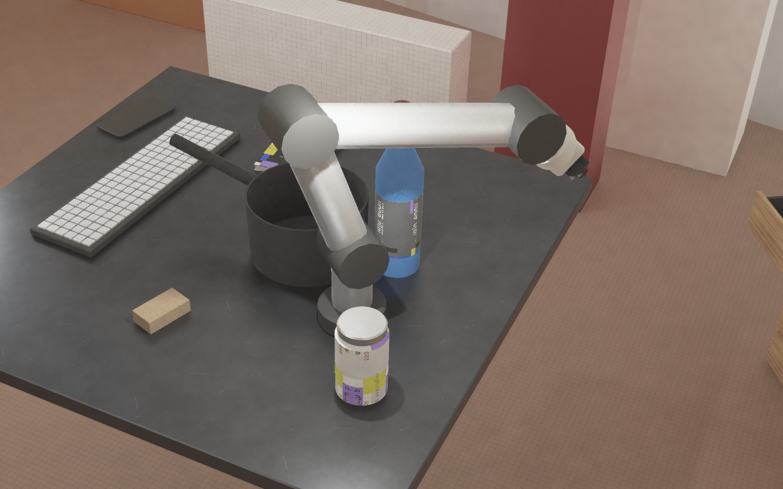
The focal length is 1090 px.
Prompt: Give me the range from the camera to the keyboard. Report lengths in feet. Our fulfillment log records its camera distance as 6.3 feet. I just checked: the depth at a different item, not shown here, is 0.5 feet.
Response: 6.3 feet from the camera.

